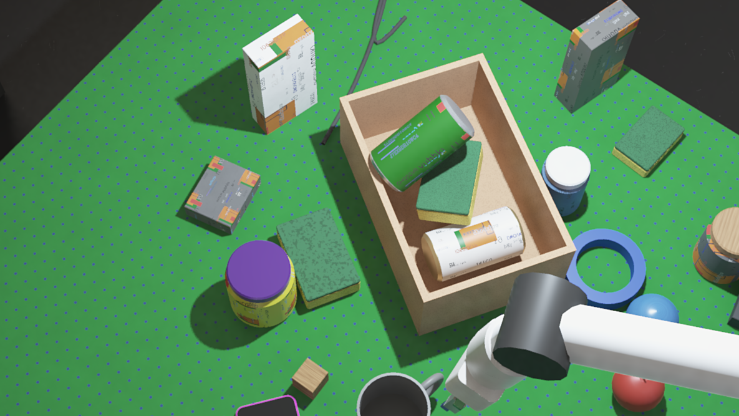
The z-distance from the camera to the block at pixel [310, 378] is 5 ft.
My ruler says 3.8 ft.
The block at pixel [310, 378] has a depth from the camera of 3.8 ft.
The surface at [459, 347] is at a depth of 3.9 ft.
